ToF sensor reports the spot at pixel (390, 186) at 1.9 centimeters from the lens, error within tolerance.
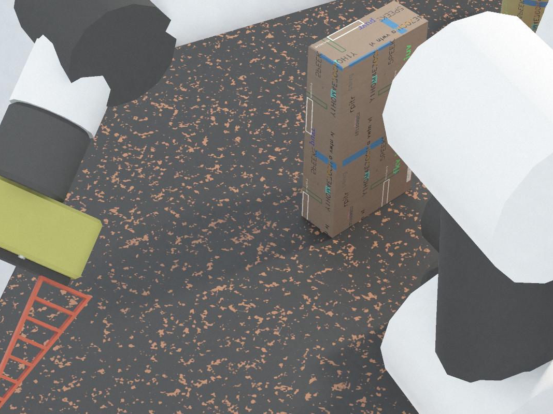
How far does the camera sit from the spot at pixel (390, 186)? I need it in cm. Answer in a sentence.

1.9 centimeters can't be right. It looks like about 136.3 centimeters.

